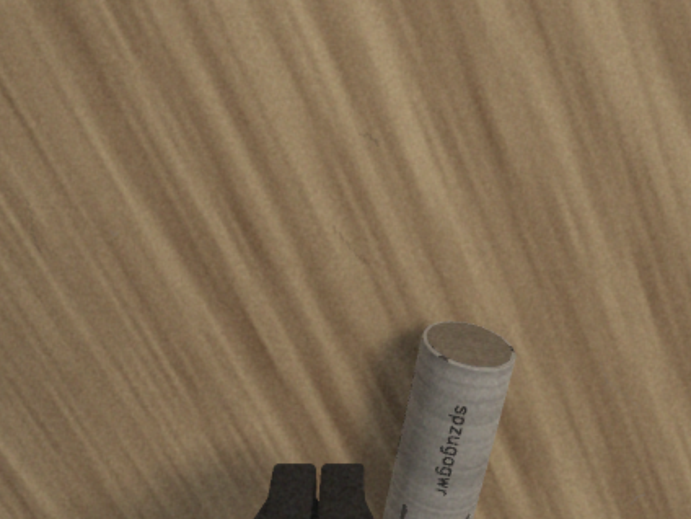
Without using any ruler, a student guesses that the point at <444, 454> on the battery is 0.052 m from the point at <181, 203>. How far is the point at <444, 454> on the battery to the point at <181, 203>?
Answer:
Around 0.07 m
